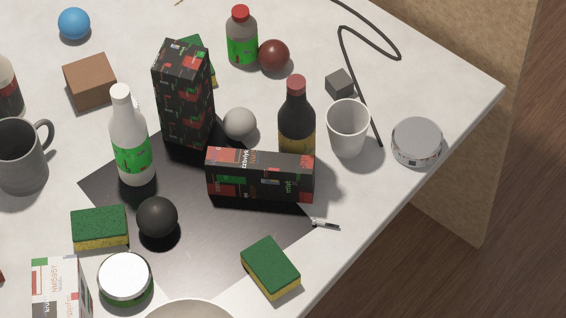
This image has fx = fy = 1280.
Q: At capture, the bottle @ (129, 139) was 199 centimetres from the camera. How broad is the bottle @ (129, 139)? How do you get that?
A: Depth = 199.0 cm (given)
Edges: (110, 138), (147, 130)
Span in pixels = √((147 − 110)² + (138 − 130)²) = 38 px
Actual span = depth × span in pixels / focal length = 199.0 × 38 / 1280 = 5.9 cm
